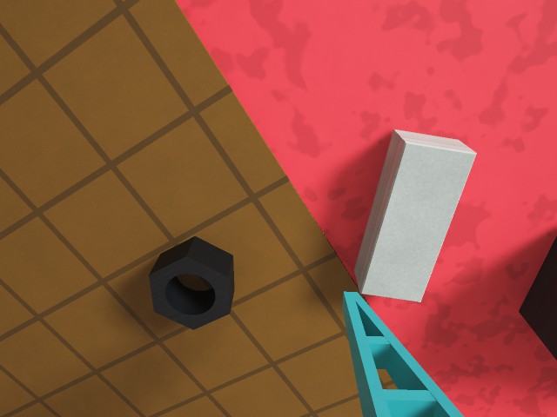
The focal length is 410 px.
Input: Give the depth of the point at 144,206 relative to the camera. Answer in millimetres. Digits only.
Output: 137
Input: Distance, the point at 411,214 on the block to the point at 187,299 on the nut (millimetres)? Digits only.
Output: 81
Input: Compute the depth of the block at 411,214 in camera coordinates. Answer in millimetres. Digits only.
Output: 122
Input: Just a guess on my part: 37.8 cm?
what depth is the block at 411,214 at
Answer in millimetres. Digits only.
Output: 122
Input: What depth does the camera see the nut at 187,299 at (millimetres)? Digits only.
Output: 146
